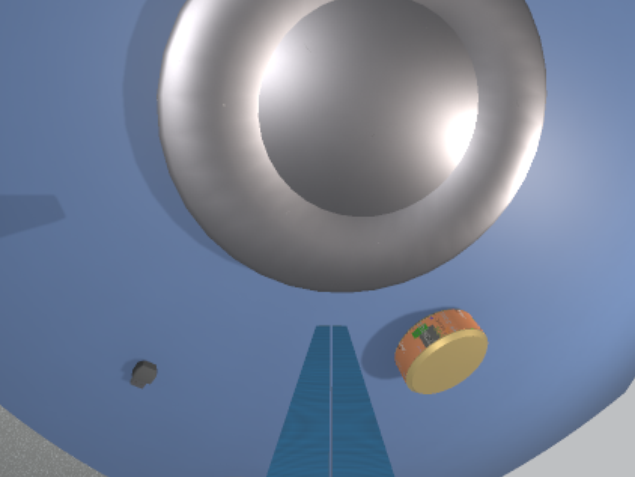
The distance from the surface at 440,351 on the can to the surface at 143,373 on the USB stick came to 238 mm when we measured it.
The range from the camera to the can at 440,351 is 272 mm.
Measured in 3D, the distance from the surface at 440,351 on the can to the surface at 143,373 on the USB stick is 238 mm.
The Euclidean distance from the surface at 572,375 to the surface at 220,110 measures 674 mm.
